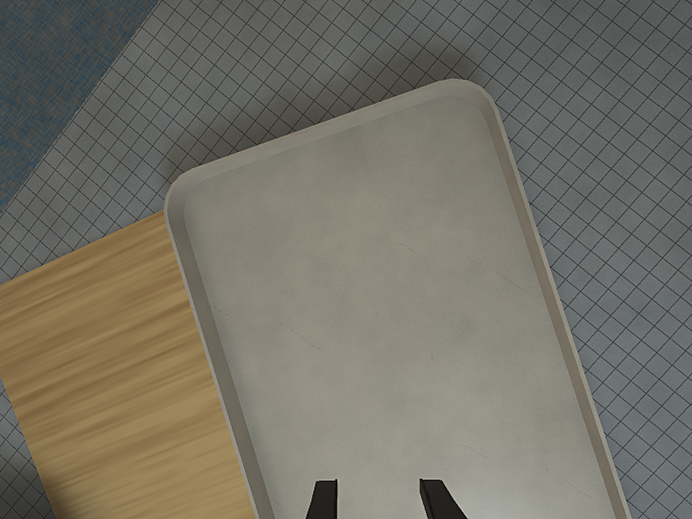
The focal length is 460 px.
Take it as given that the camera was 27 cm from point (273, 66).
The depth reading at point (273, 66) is 27 cm.
